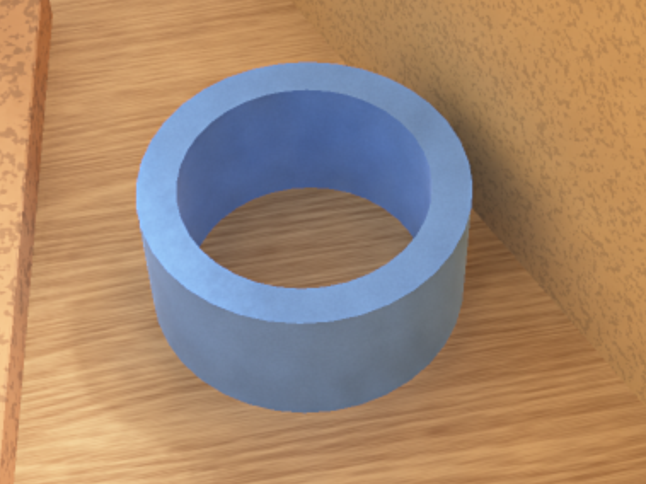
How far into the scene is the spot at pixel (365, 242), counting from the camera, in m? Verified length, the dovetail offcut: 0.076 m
0.51
